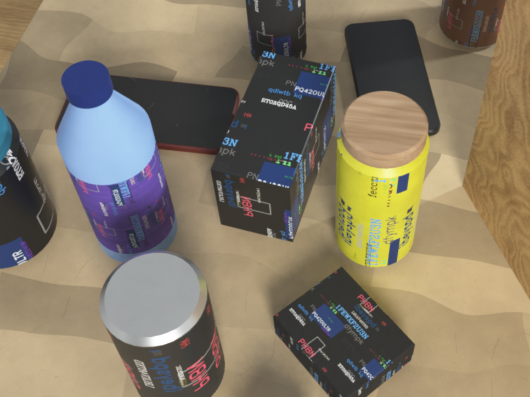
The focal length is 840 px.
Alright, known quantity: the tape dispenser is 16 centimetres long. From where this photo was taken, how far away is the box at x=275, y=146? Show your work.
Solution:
True span ~ 14.6 cm
Endpoints: (243, 229), (304, 60)
Span in pixels = sqrt((304 - 243)**2 + (229 - 60)**2) = 180 px
Distance = focal length * true span / span in pixels = 840 * 14.6 / 180 = 68.1 cm
